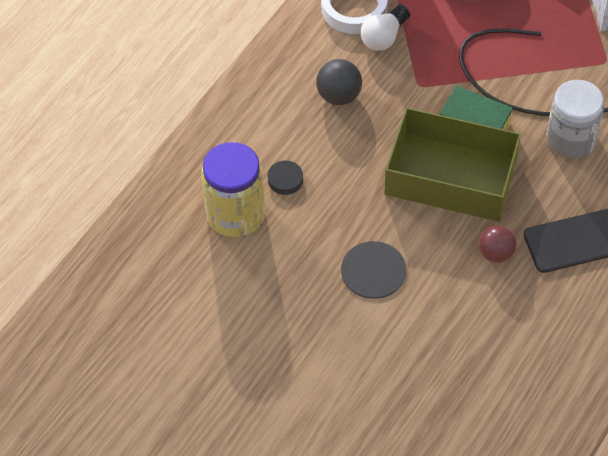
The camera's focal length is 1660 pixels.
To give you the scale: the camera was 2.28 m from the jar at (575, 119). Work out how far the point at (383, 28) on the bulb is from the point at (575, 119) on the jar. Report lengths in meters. Around 0.33 m.
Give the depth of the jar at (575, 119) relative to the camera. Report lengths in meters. 2.28 m.
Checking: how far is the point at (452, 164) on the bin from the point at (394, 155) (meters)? Around 0.09 m.
